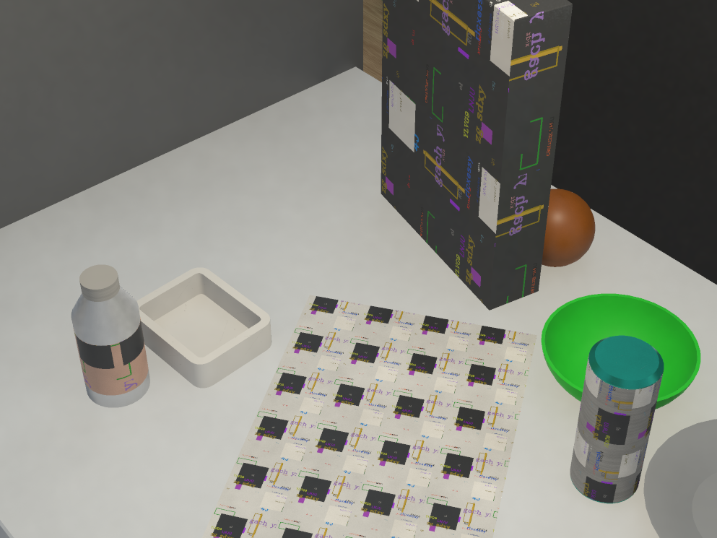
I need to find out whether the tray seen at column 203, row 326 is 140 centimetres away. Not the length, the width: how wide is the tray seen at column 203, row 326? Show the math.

Distance ≈ 105.7 cm
Endpoints: (157, 354), (245, 297)
Span in the image = √((245 - 157)² + (354 - 297)²) = 105 px
Focal length ≈ 1210 px
True span = distance × span in the image / focal length = 105.7 × 105 / 1210 = 9.2 cm
